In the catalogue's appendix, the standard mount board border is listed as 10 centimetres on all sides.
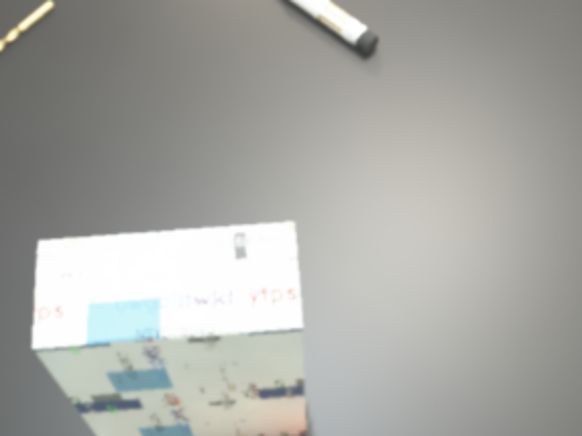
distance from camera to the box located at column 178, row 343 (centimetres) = 35
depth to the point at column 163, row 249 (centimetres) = 35
